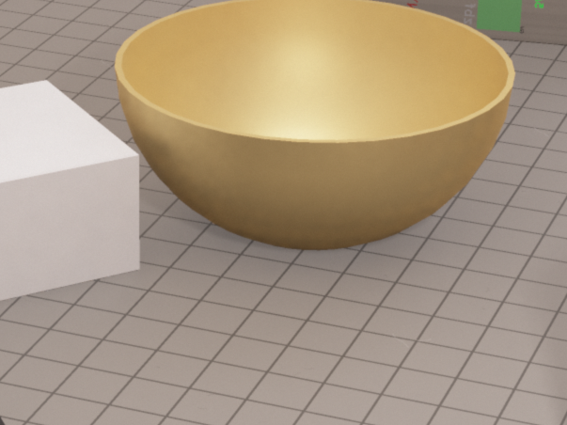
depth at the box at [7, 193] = 968 mm
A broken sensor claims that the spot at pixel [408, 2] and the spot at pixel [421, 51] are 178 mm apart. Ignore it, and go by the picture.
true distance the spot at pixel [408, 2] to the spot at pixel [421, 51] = 183 mm
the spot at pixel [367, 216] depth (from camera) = 994 mm
